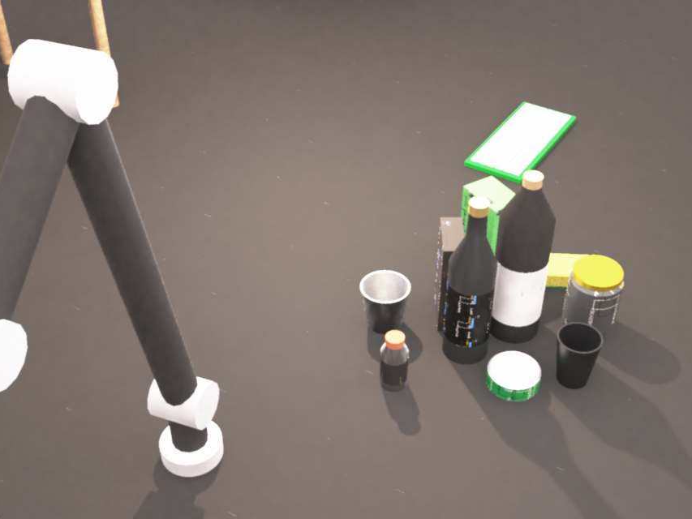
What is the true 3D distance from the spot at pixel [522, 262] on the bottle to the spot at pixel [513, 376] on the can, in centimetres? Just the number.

18.1

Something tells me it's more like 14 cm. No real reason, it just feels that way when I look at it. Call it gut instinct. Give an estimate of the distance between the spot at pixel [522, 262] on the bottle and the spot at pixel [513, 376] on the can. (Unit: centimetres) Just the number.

18.1

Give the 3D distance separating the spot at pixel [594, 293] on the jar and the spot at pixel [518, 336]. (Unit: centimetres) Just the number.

14.5

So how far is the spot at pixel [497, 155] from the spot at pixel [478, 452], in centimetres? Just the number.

80.9

